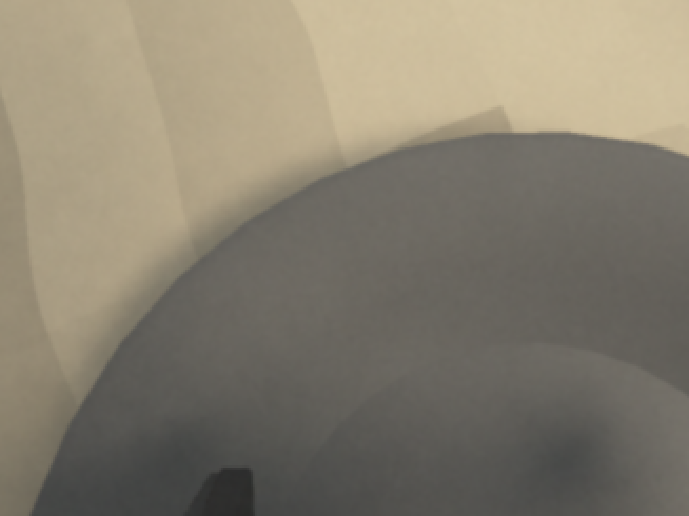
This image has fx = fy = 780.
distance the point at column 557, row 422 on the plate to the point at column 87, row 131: 14.2 cm
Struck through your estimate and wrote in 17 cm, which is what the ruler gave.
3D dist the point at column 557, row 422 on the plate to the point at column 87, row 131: 17 cm
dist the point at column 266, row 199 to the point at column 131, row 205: 4.2 cm
